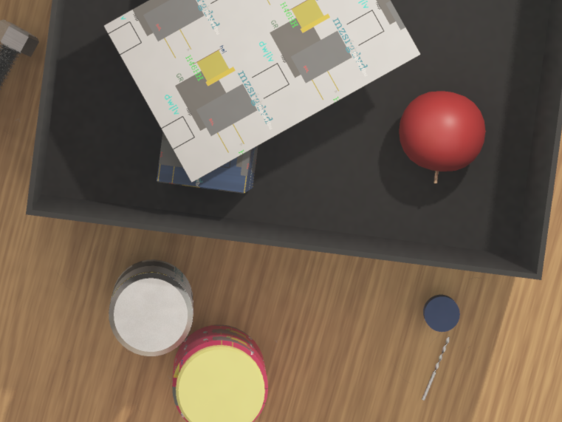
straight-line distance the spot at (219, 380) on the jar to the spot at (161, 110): 0.22 meters
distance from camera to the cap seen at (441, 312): 2.82 meters
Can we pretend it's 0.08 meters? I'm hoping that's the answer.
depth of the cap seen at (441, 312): 2.82 meters
